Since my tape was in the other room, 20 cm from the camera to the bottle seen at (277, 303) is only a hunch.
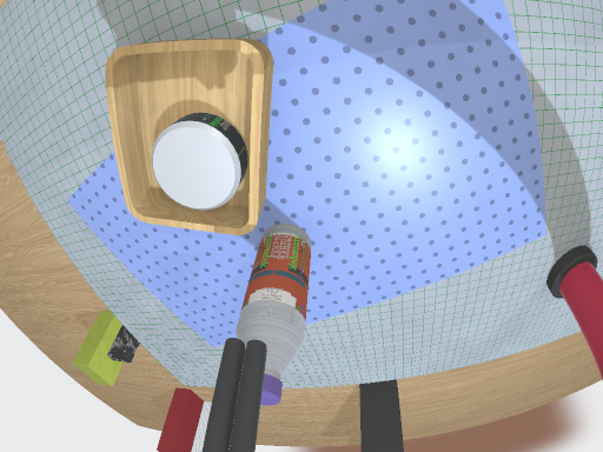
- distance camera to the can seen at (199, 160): 23.9 cm
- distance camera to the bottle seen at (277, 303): 23.1 cm
